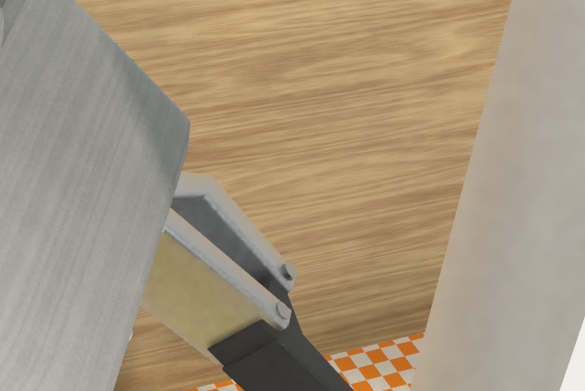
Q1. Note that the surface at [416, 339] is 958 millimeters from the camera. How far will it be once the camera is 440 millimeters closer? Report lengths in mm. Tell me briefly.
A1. That would be 518 millimeters.

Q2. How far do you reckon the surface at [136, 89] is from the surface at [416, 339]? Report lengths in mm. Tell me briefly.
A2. As the crow flies, the surface at [136, 89] to the surface at [416, 339] is 551 millimeters.

